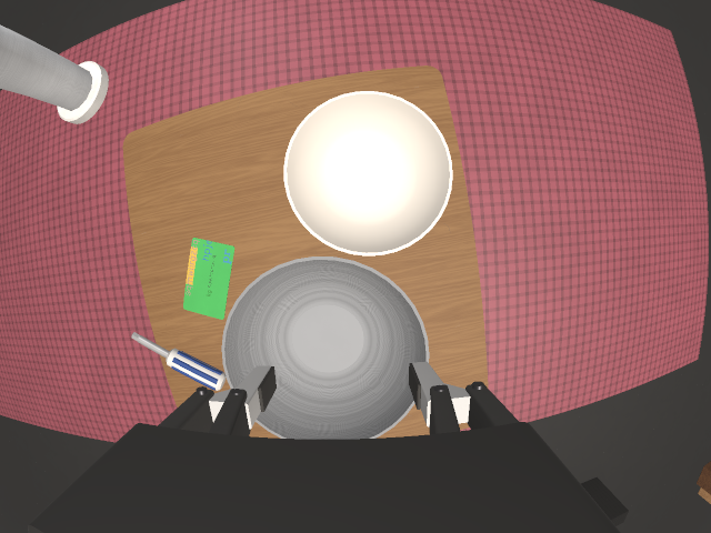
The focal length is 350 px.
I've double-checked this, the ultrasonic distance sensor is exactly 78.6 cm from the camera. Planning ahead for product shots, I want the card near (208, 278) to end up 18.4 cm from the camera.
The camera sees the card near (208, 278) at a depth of 36.8 cm.
